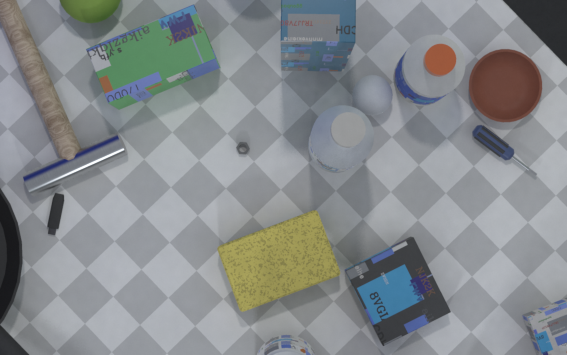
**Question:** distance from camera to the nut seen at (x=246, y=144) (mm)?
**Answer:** Around 1159 millimeters.

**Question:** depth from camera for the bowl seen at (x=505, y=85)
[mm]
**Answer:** Around 1163 millimeters.

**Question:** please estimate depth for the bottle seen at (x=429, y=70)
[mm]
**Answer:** Around 1025 millimeters.

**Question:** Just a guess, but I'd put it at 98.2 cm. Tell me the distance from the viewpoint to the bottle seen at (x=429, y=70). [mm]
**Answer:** Around 1025 millimeters.

